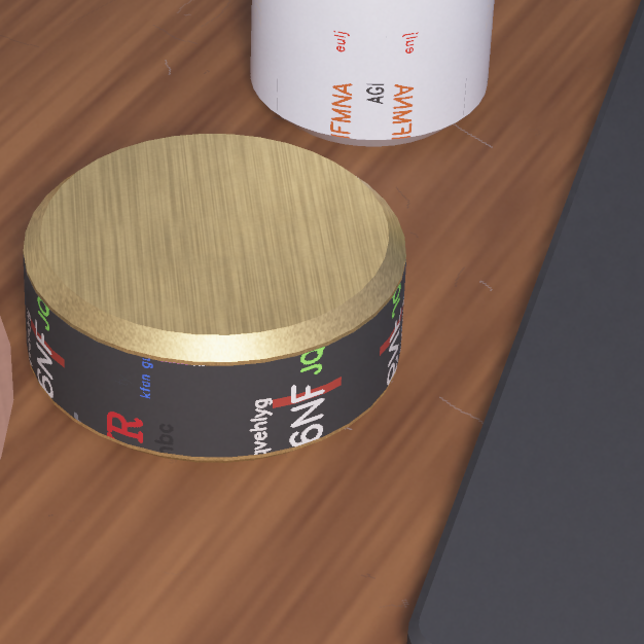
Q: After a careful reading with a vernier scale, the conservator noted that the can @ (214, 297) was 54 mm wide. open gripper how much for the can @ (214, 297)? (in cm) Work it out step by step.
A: Real size = 5.4 cm (from the question)
No estimate is needed, so the answer is 5.4 cm.
